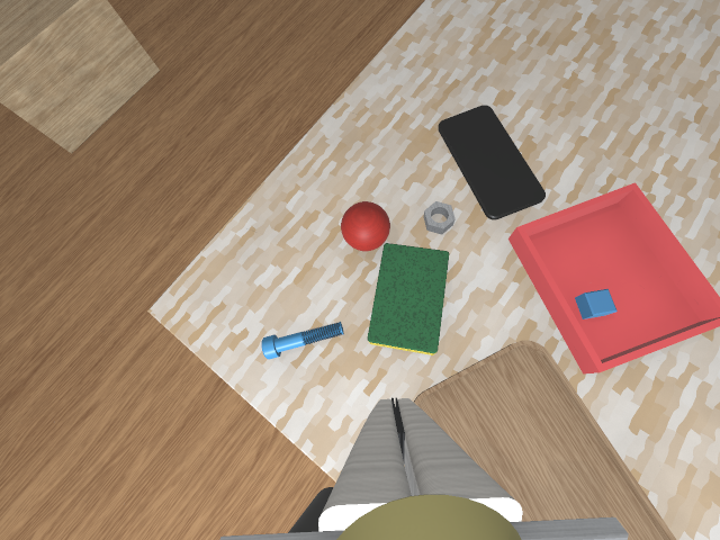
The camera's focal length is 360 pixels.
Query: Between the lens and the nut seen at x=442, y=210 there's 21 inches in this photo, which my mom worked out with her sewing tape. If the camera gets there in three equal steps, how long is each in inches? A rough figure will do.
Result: 7 inches.
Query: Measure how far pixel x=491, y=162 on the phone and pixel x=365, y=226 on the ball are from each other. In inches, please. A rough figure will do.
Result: ~9 inches.
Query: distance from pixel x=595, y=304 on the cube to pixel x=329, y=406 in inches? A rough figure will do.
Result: ~14 inches.
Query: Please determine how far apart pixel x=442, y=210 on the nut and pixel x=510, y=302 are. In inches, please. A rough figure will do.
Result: ~6 inches.
